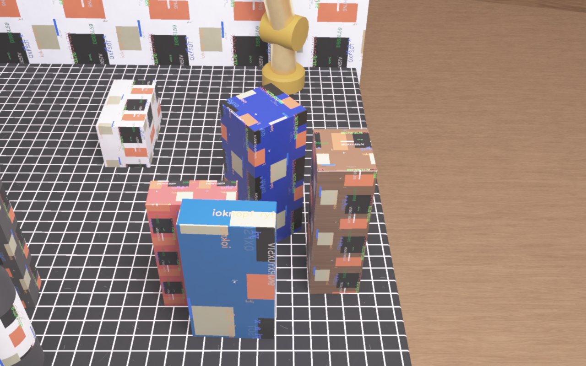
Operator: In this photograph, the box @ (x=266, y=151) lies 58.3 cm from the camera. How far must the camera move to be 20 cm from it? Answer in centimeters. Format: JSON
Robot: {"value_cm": 38.3}
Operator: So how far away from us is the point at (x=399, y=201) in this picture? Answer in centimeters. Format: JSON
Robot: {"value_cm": 186.6}
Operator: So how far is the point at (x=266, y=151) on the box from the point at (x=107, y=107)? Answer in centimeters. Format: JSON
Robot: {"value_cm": 28.4}
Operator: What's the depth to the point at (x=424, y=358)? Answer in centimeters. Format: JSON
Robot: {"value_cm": 144.8}
